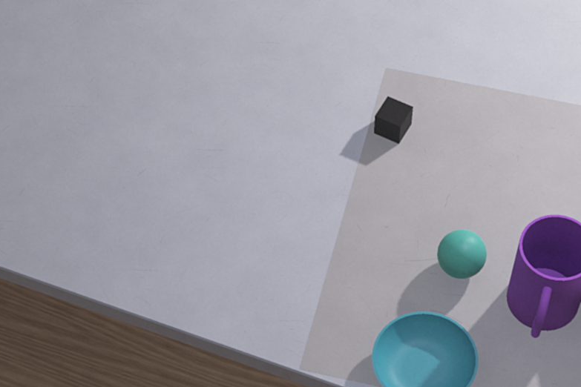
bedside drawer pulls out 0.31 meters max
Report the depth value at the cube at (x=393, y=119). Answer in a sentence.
The camera sees the cube at (x=393, y=119) at a depth of 1.55 meters.
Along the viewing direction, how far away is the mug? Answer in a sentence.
The mug is at a depth of 1.46 meters.
